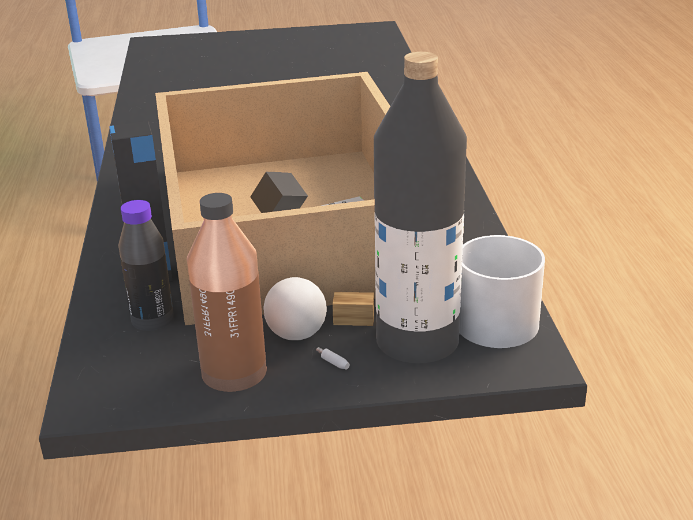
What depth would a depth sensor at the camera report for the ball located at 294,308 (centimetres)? 101
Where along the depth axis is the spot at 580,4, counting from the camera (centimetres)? 464
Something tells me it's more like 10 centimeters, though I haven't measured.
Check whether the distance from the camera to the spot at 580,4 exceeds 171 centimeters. Yep
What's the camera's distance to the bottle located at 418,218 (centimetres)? 92
